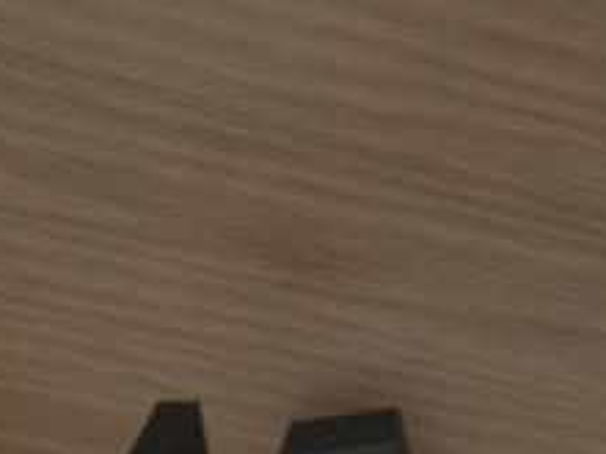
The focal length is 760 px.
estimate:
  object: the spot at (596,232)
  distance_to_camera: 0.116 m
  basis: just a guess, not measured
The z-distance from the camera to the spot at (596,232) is 0.145 m.
